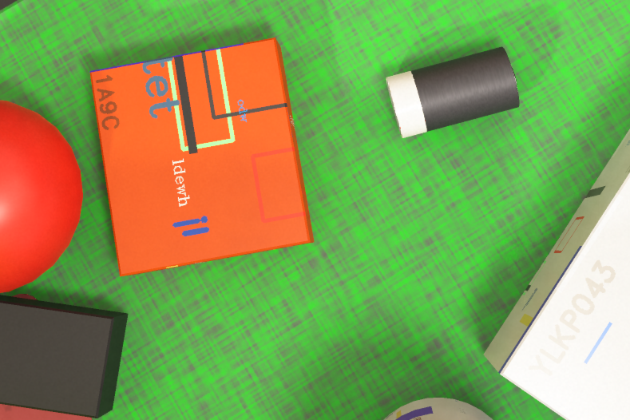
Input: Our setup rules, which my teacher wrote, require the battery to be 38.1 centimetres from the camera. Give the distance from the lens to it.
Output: about 49.4 centimetres
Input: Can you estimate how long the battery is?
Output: about 5 centimetres
